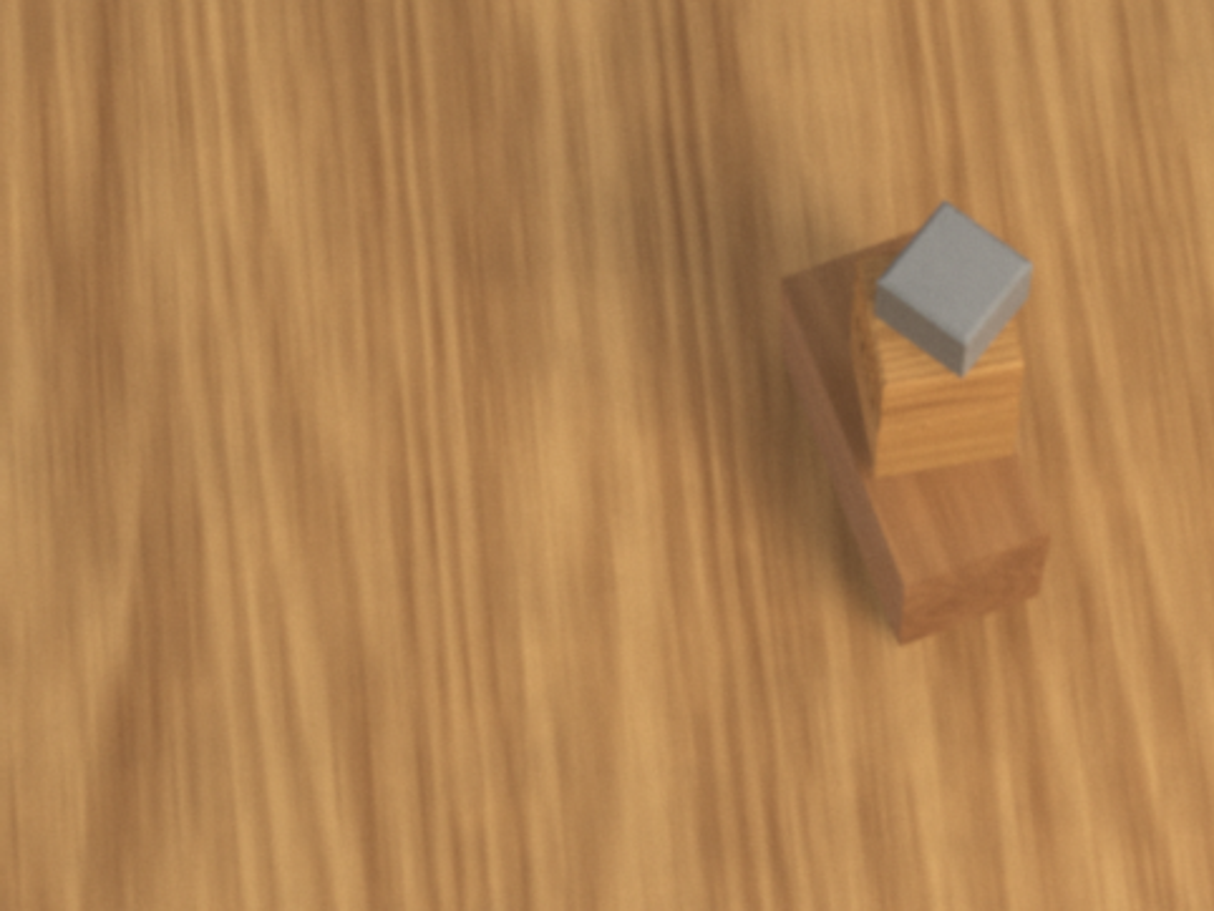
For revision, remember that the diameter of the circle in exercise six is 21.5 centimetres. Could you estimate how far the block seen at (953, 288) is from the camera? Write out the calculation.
Real size ≈ 3.2 cm
Edge pixels: (902, 251), (1003, 325)
Apparent size = √((1003 − 902)² + (325 − 251)²) = 125 px
Focal length ≈ 4320 px
Distance from the camera = focal length × real size / apparent size = 4320 × 3.2 / 125 = 110.6 cm
